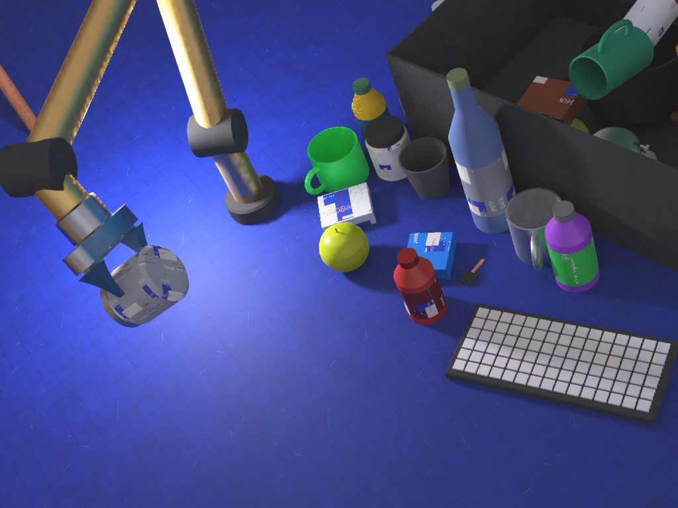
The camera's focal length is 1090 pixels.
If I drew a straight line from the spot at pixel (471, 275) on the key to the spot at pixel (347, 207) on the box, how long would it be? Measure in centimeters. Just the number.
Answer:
26
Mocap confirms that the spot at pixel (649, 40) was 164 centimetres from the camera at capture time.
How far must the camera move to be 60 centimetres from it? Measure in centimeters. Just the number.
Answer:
104
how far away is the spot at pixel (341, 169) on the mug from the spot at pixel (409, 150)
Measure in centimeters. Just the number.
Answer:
12
